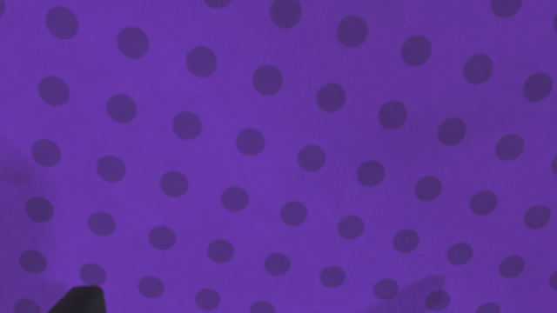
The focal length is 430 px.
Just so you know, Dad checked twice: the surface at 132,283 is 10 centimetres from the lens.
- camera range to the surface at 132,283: 10 centimetres
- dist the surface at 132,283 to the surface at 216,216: 2.6 centimetres
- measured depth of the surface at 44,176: 9.1 centimetres
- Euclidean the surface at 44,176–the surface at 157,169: 2.4 centimetres
